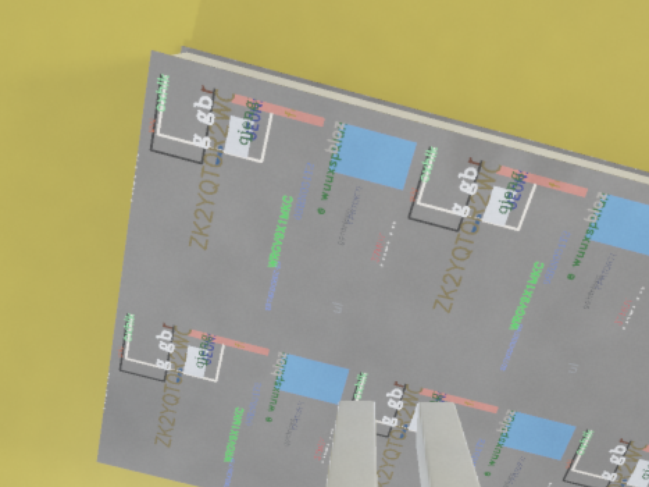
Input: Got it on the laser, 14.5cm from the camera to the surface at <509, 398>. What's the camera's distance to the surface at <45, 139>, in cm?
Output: About 15.4cm
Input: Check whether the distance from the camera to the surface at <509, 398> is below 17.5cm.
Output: Yes
